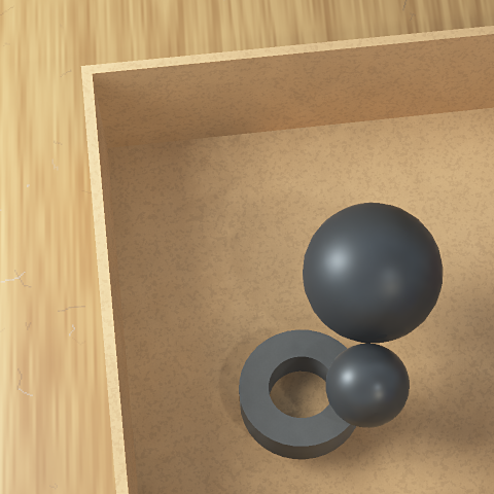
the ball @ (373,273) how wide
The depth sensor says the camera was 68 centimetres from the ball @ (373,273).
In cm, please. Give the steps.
Depth ≈ 68.0 cm (your figure)
Edge pixels: (303, 273), (442, 273)
Apparent span = 442 − 303 = 139 px
Focal length ≈ 1510 px
Actual span = depth × apparent span ÷ focal length = 68.0 × 139 ÷ 1510 = 6.3 cm
